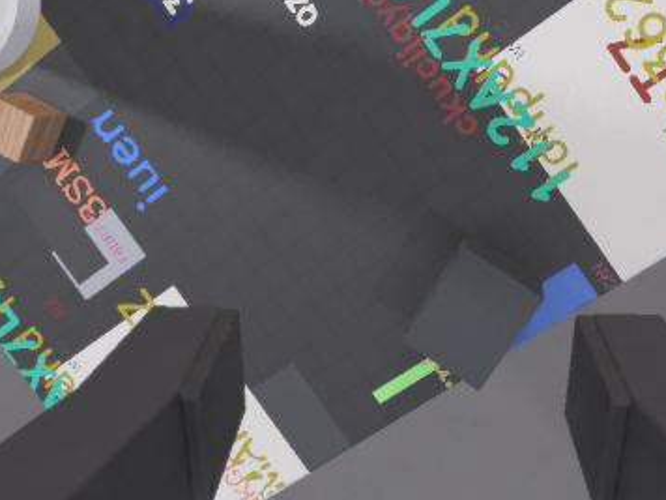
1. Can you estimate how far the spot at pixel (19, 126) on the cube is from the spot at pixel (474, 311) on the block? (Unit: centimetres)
24.8 cm
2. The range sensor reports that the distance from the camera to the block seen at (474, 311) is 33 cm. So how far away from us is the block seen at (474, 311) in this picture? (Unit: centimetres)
33 cm
